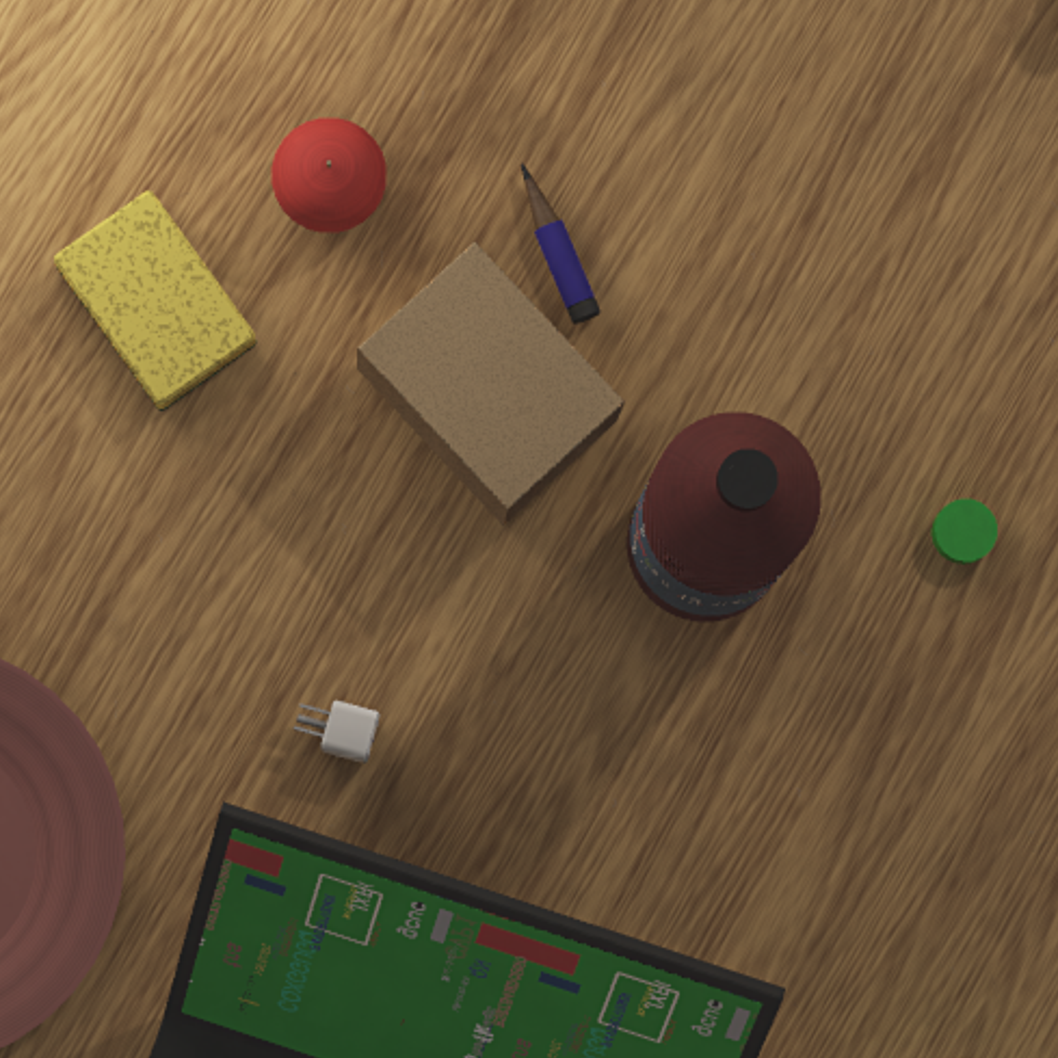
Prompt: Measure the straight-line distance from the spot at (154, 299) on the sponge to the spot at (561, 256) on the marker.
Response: 0.2 metres.

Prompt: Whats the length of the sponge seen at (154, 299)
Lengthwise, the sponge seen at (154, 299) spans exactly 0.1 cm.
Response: It looks closer to 0.1 metres, so I'd double-check that 0.1 cm.

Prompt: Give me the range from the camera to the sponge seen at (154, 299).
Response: 2.8 metres.

